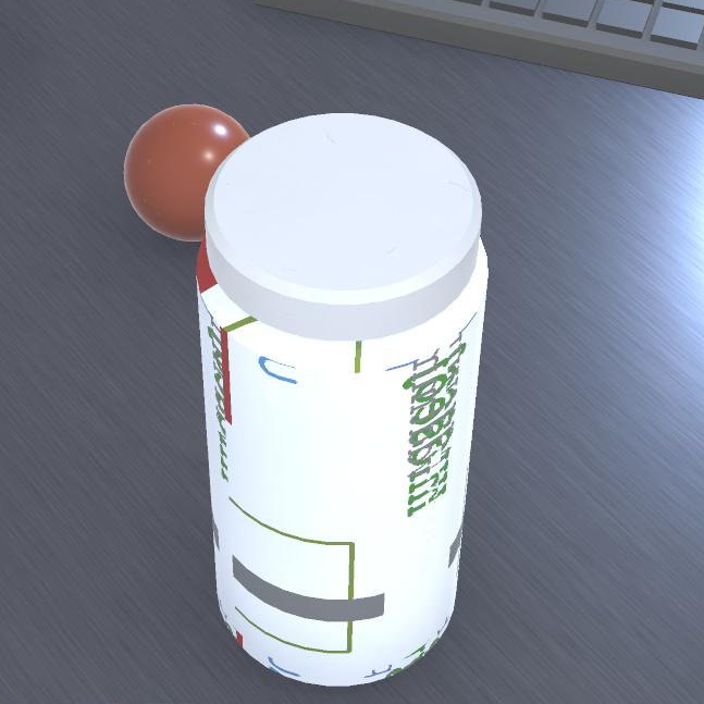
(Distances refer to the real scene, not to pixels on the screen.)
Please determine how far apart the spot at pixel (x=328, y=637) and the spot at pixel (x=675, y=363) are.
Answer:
Around 160 millimetres, point to point.
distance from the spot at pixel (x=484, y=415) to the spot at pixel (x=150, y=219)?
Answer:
About 121 millimetres, straight-line.
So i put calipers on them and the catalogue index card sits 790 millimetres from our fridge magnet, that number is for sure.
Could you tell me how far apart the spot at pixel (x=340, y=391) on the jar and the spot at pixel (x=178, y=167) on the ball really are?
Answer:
About 190 millimetres.
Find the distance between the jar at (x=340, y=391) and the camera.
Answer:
The depth is 394 millimetres.
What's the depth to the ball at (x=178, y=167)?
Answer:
About 566 millimetres from the camera.
